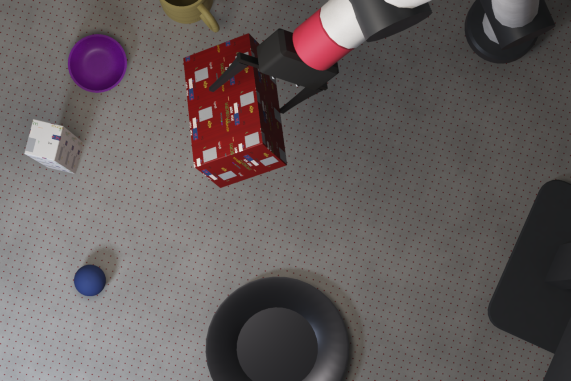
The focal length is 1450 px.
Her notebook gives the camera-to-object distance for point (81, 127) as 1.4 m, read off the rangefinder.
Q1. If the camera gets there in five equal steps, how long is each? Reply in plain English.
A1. It works out to 0.28 m.

